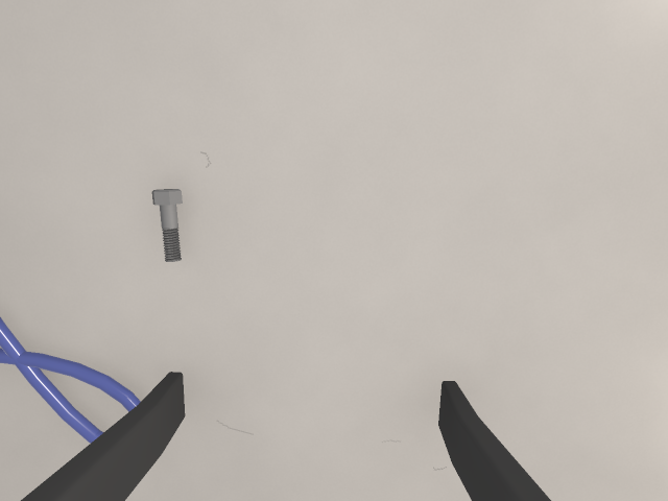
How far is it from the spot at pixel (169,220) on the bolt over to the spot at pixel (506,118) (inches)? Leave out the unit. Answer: 4.9
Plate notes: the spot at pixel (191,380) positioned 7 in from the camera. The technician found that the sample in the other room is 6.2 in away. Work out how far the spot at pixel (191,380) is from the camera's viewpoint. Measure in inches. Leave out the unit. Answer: 7
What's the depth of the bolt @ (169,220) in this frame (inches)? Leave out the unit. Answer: 6.2
